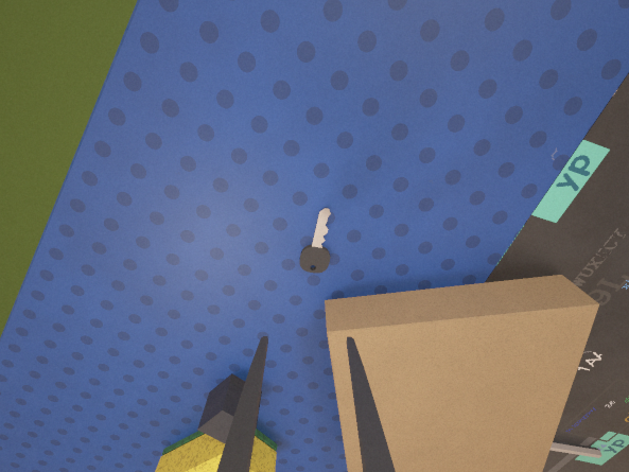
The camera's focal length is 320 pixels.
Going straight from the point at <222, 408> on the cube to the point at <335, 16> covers 25.7 centimeters.
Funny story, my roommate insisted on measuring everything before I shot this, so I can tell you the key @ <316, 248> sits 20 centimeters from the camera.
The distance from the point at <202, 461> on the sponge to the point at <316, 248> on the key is 20.4 centimeters.
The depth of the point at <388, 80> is 16 centimeters.
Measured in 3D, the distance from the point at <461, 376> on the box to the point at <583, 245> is 11.4 centimeters.
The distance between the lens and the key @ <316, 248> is 20 centimeters.
